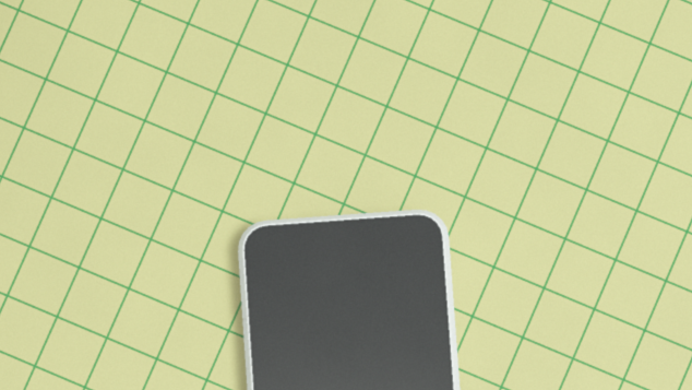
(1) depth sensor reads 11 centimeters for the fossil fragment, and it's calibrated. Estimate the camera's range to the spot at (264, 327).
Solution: 201 centimeters
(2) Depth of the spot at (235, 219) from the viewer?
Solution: 202 centimeters
